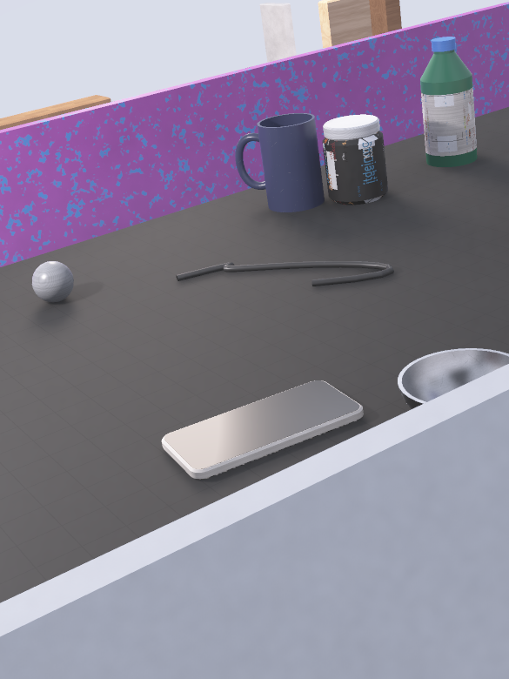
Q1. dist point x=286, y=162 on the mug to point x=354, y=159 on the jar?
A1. about 0.08 m

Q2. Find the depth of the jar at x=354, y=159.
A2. about 1.251 m

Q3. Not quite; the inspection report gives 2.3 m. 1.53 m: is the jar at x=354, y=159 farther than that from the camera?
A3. yes

